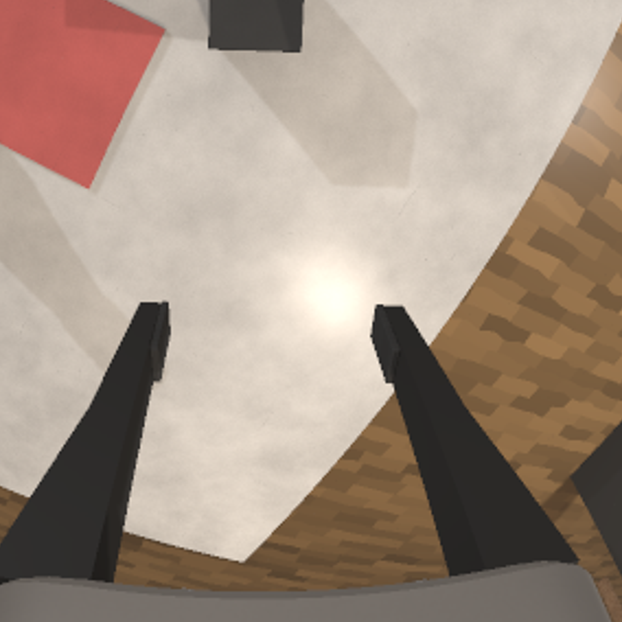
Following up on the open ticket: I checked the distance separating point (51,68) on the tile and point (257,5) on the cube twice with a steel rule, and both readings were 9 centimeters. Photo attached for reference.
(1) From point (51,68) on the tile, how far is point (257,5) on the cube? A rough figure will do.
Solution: 9 centimeters
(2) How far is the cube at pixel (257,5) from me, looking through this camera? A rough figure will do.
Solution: approx. 15 centimeters
